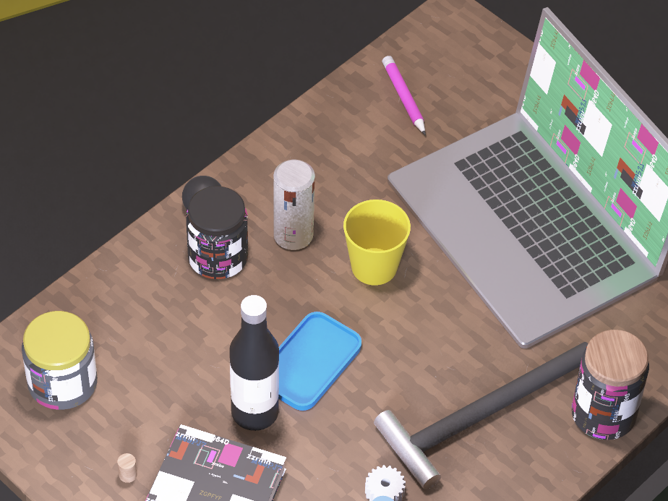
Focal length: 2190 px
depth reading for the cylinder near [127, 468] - 2.67 m
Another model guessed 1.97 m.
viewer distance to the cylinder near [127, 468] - 2.67 m
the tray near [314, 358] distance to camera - 2.81 m
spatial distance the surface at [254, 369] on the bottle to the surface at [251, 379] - 0.02 m
